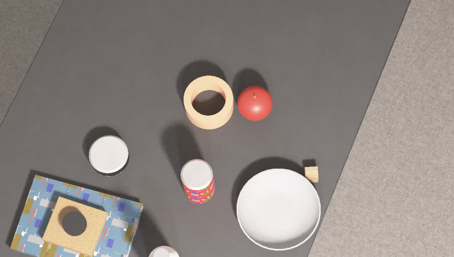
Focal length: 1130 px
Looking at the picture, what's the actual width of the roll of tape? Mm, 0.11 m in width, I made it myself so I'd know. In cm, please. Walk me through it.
Physical span = 11.0 cm (your figure)
Answer: 11.0 cm
